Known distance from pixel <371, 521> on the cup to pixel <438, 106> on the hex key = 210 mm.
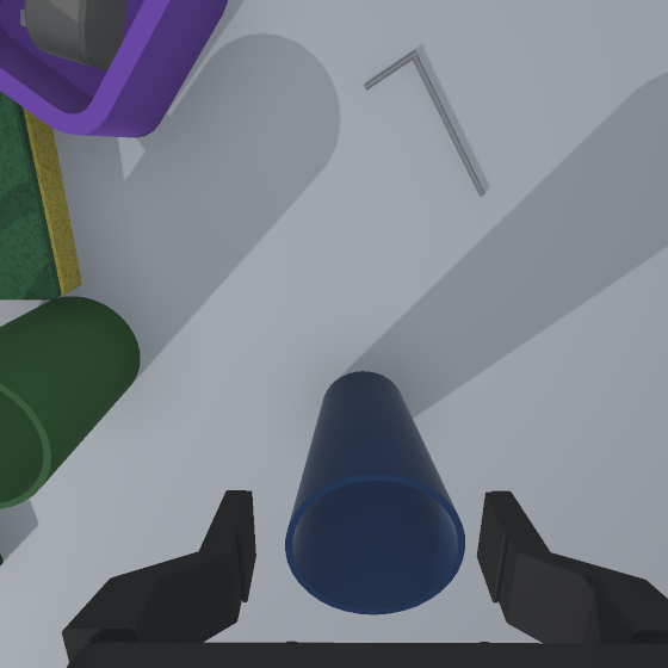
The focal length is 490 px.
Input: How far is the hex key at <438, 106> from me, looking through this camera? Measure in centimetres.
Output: 24.1
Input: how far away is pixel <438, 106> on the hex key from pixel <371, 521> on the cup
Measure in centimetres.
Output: 21
